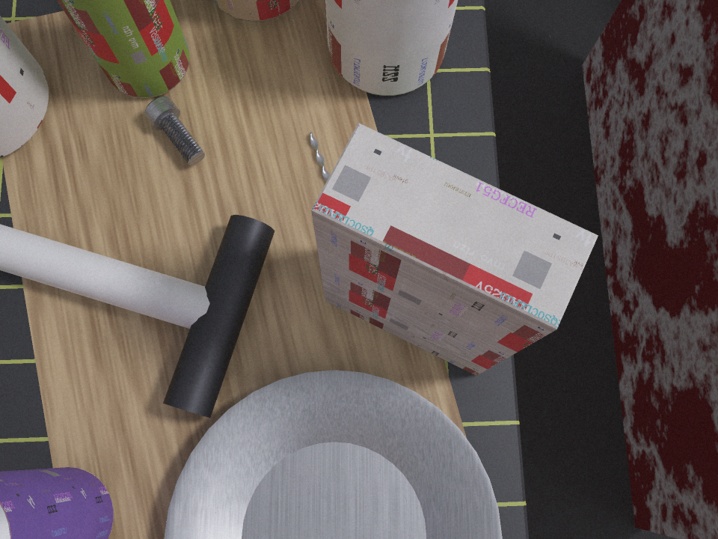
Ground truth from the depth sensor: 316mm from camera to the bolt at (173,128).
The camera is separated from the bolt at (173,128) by 316mm.
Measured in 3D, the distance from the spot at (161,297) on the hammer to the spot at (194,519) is 85mm.
